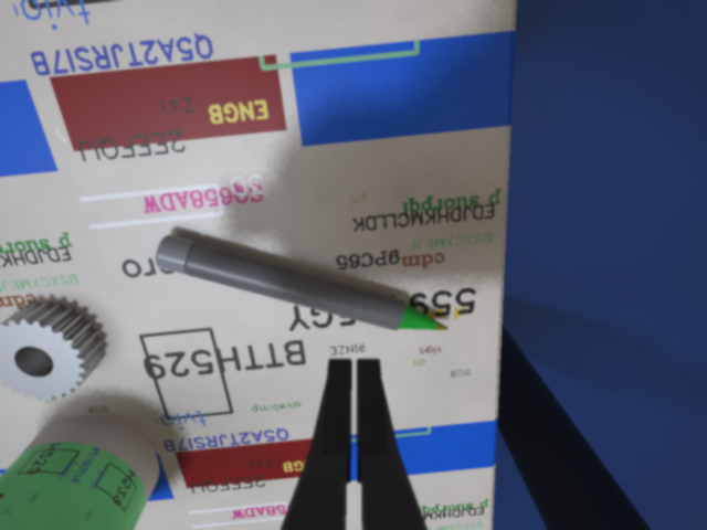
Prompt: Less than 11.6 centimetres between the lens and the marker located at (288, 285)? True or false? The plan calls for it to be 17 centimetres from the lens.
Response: false

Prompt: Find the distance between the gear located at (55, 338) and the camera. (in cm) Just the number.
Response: 15.1

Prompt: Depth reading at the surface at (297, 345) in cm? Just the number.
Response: 17.3

